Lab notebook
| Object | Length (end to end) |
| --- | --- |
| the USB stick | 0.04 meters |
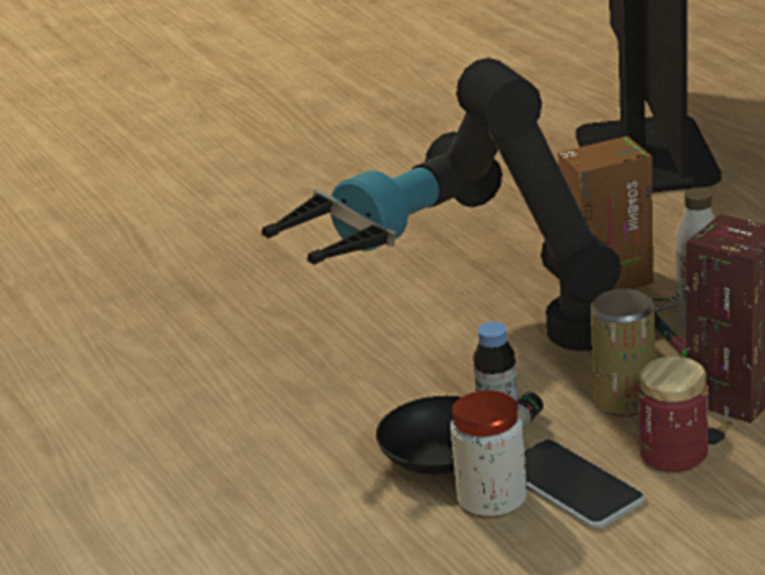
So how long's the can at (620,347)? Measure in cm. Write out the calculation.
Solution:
Distance ≈ 185.7 cm
Edges: (621, 289), (625, 416)
Apparent size = sqrt((625 - 621)^2 + (416 - 289)^2) = 127 px
Focal length ≈ 1770 px
Real size = distance * apparent size / focal length = 185.7 * 127 / 1770 = 13.3 cm
